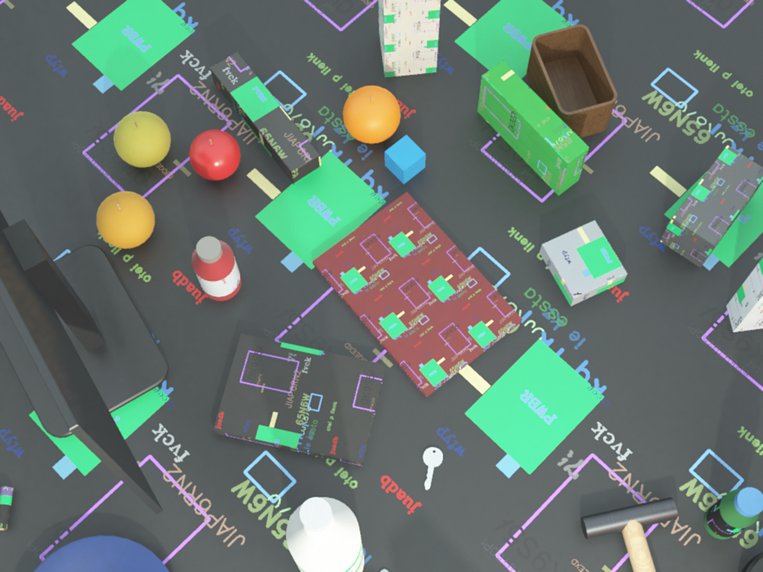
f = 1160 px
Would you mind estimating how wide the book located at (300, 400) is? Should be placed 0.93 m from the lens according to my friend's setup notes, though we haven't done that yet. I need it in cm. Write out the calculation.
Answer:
Distance from the camera ≈ 143.0 cm
Endpoints: (288, 448), (310, 348)
Apparent size = √((310 - 288)² + (448 - 348)²) = 102 px
True size = distance from the camera · apparent size / focal length = 143.0 · 102 / 1160 = 12.6 cm
